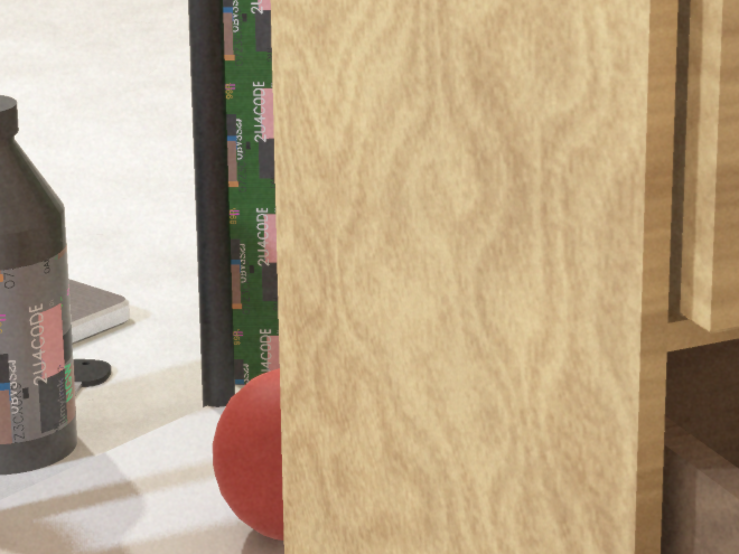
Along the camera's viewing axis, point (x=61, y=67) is 1730 millimeters out.
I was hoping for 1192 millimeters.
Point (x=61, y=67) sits 1730 millimeters from the camera.
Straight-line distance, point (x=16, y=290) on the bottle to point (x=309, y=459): 390 millimeters.
